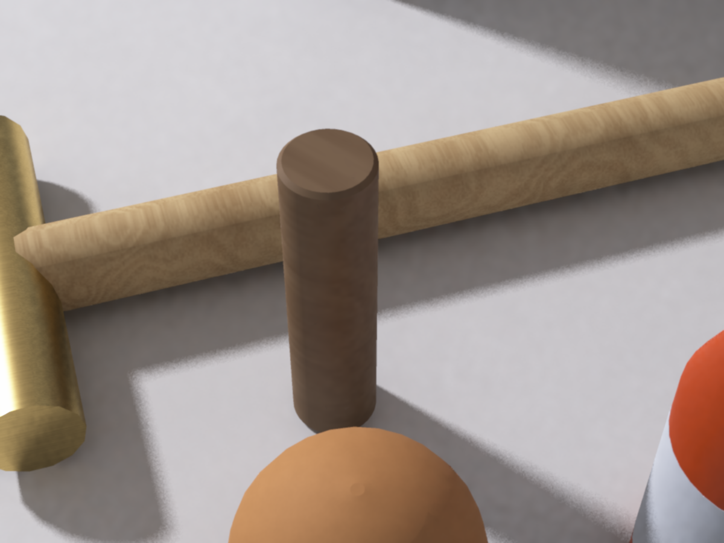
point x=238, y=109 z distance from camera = 416 mm.
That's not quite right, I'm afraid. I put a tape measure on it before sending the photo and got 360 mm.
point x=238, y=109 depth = 360 mm.
